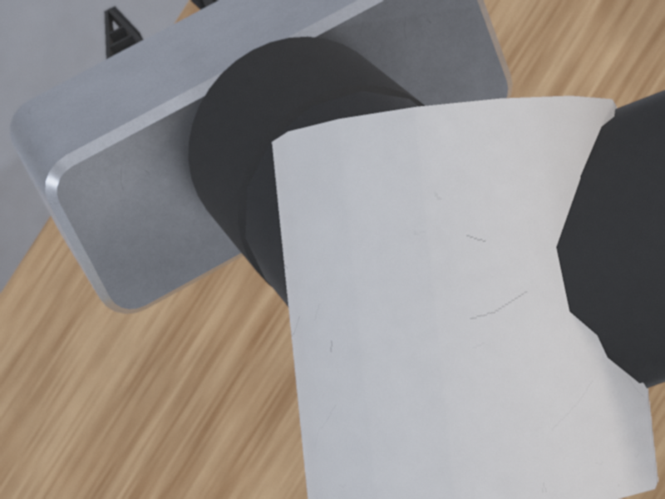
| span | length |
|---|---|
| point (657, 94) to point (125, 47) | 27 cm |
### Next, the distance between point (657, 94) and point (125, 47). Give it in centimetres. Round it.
27 cm

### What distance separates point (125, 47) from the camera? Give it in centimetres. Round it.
roughly 65 cm

